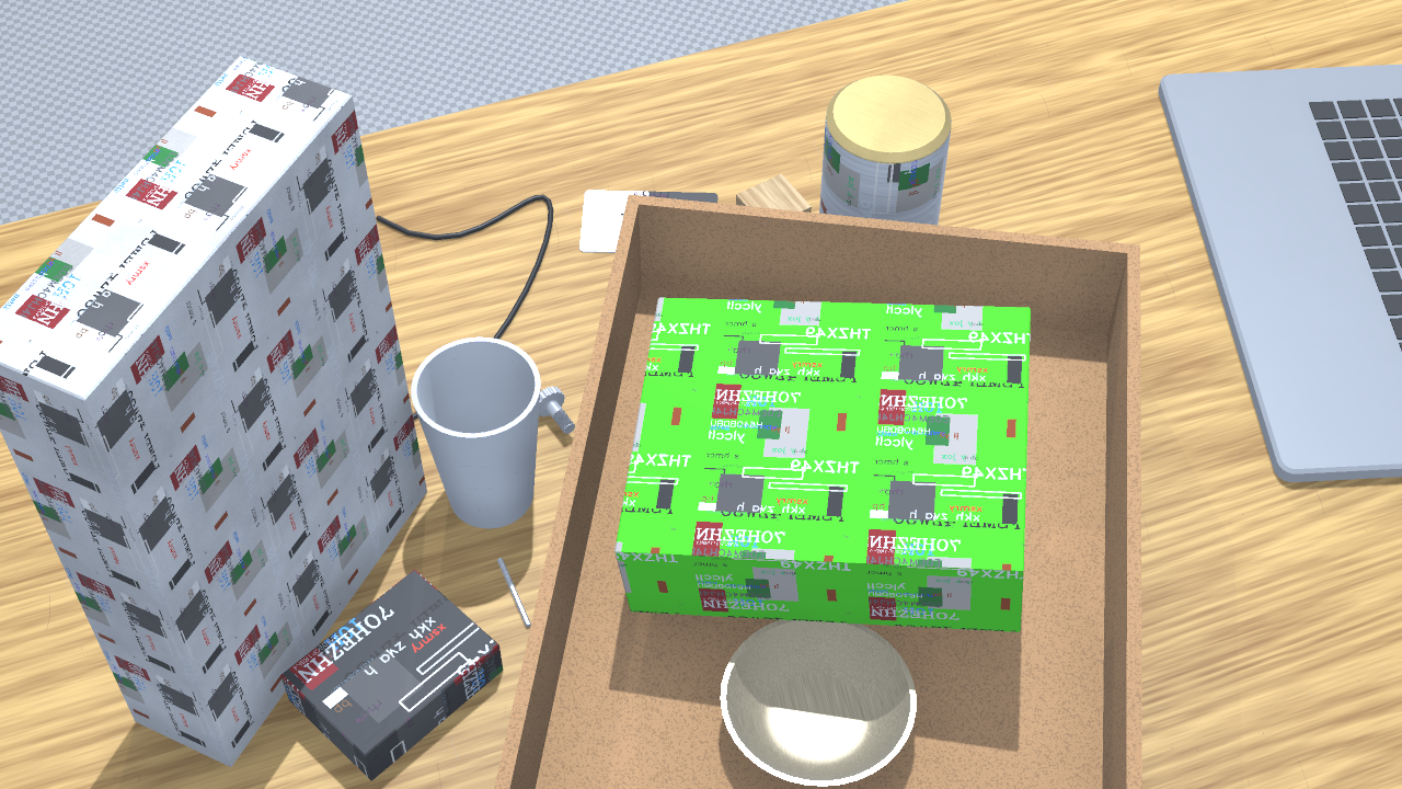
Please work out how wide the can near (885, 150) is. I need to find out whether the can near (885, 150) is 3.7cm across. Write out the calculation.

Depth ≈ 113.5 cm
Edges: (824, 141), (946, 153)
Size in pixels = √((946 - 824)² + (153 - 141)²) = 123 px
Focal length ≈ 1940 px
Actual size = depth × size in pixels / focal length = 113.5 × 123 / 1940 = 7.2 cm
